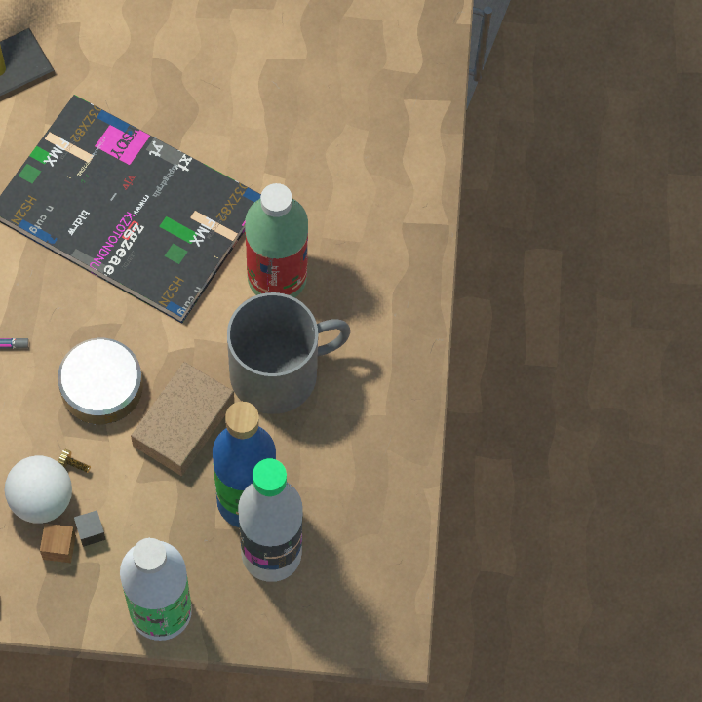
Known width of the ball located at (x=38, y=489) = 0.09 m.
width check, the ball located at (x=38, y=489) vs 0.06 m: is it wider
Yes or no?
Yes
